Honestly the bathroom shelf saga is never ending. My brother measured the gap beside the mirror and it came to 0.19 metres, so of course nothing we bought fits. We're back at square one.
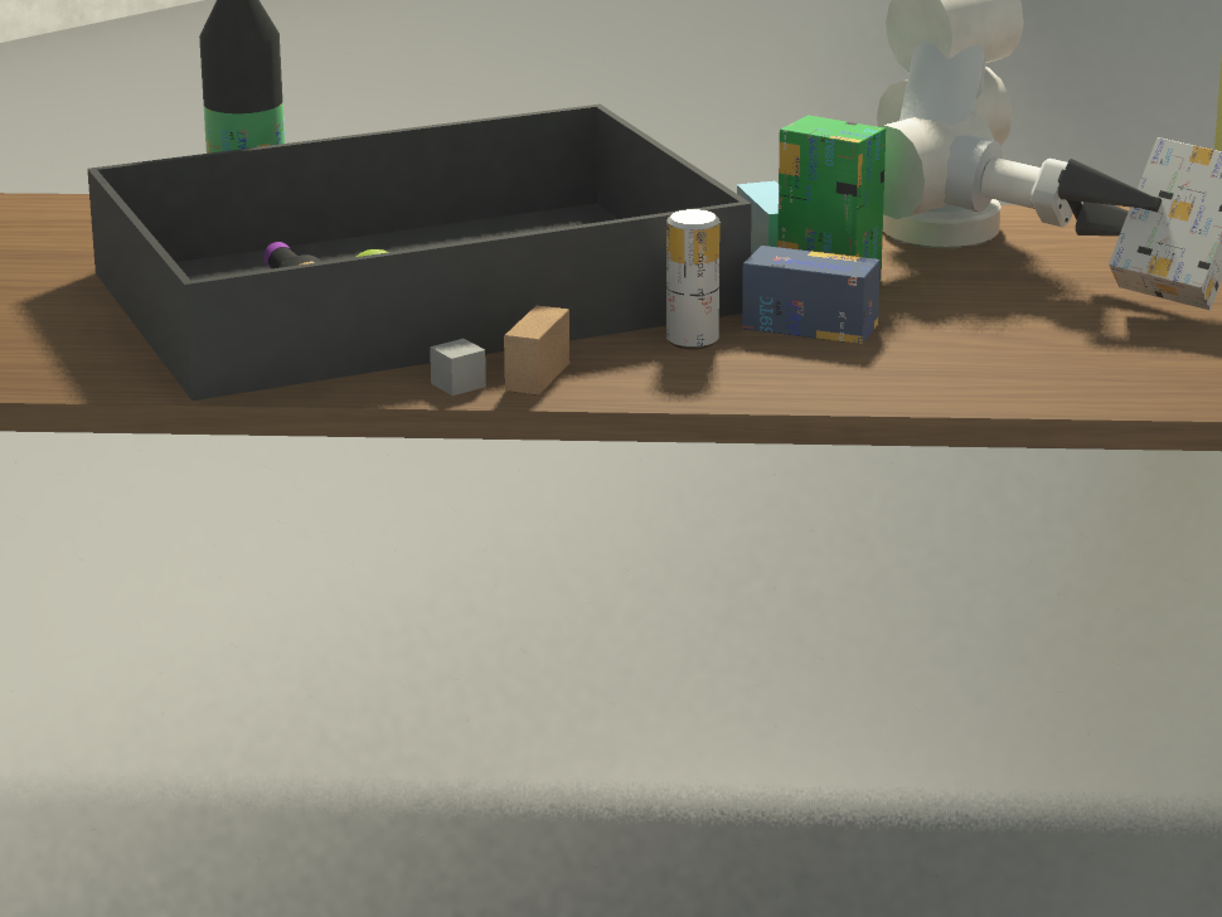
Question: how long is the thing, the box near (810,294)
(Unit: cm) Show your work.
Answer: Depth ≈ 282.3 cm
Edge pixels: (743, 286), (878, 302)
Apparent size = √((878 − 743)² + (302 − 286)²) = 136 px
Focal length ≈ 2770 px
Actual size = depth × apparent size / focal length = 282.3 × 136 / 2770 = 13.9 cm
